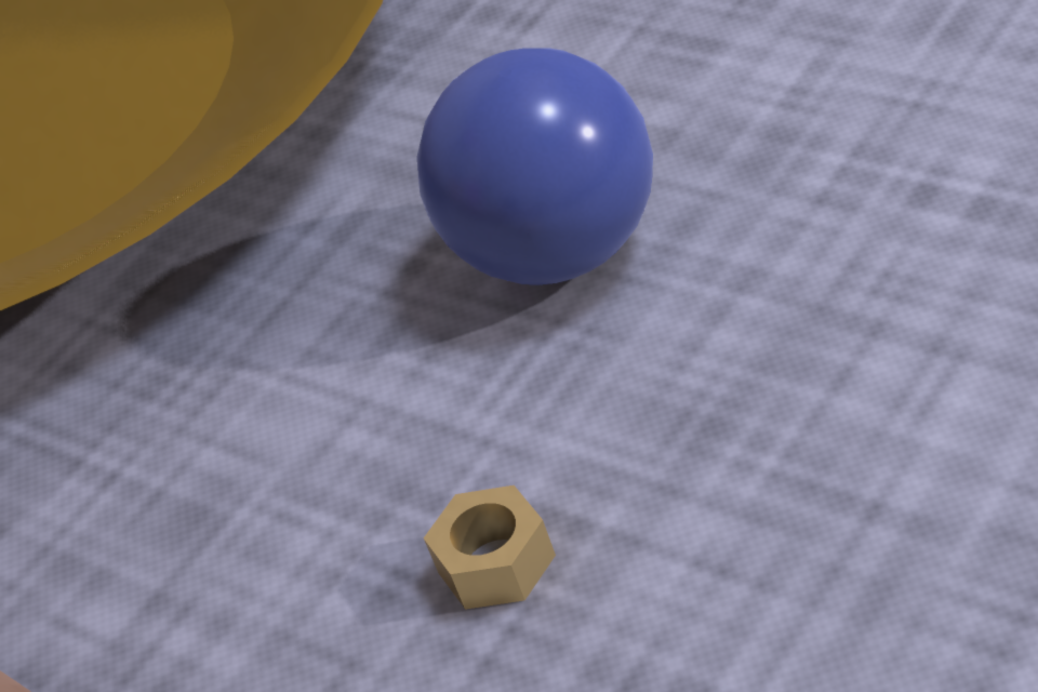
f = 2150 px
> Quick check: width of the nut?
17 mm
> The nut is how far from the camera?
328 mm
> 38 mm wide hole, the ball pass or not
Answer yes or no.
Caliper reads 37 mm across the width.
Yes
